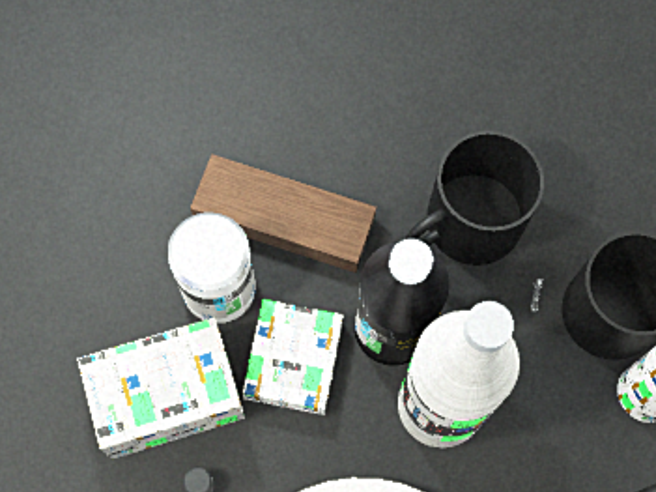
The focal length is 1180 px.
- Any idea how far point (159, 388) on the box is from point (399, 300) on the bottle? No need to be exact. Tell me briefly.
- ~23 cm
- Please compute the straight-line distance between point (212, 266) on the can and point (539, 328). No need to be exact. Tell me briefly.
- approx 31 cm
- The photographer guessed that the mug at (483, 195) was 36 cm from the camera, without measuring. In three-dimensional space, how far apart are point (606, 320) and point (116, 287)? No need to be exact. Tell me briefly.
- Just about 43 cm.
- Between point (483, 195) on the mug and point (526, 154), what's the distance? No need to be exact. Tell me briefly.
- Close to 9 cm.
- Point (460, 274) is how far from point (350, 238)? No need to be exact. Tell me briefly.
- That's roughly 11 cm.
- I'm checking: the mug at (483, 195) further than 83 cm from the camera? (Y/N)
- Y
